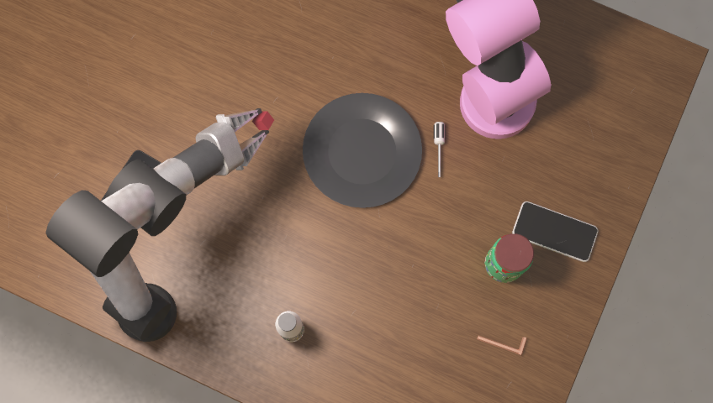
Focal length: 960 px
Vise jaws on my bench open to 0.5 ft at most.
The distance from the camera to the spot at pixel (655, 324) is 8.5 ft.
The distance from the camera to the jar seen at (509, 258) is 5.4 ft.
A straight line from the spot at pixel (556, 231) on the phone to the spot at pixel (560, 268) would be 0.2 ft long.
